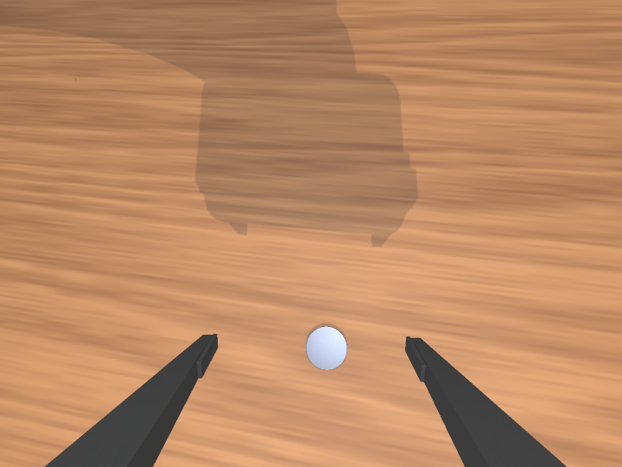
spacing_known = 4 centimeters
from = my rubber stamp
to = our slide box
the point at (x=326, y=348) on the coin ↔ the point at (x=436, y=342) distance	6 centimeters
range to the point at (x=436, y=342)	16 centimeters
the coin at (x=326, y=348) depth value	16 centimeters
